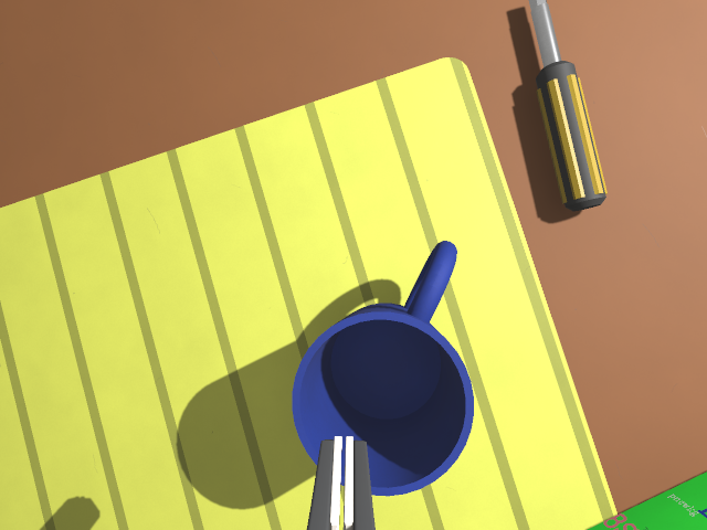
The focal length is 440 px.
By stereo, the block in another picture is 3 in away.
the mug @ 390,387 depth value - 10 in
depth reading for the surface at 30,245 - 11 in
